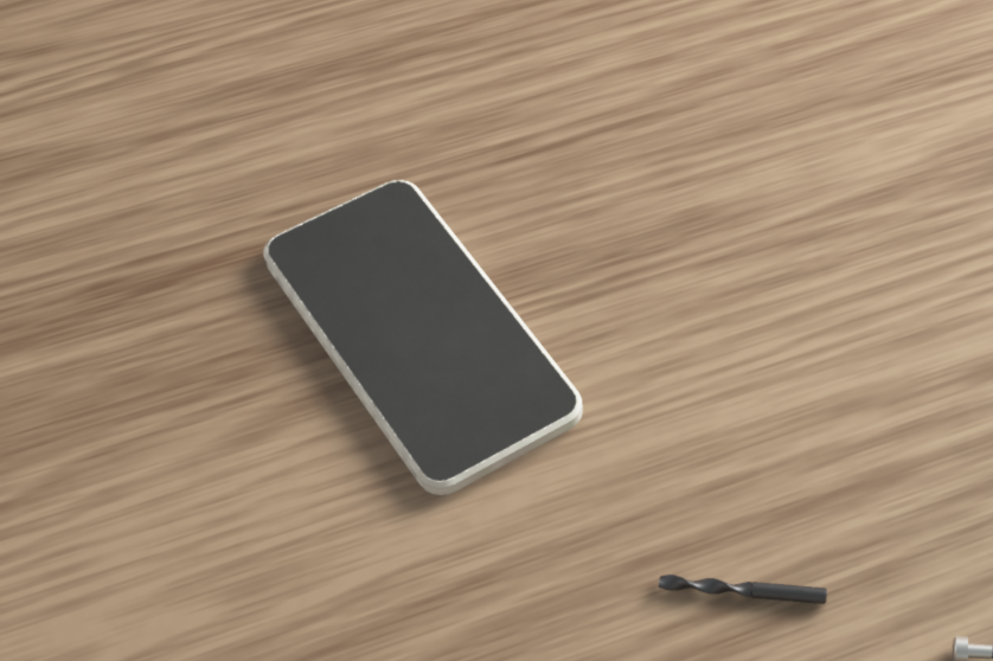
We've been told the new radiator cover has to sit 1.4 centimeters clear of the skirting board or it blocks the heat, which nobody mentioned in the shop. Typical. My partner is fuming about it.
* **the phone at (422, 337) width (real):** 6.9 centimeters
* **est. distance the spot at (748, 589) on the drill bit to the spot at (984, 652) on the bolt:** 8.5 centimeters
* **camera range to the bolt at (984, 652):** 65.9 centimeters
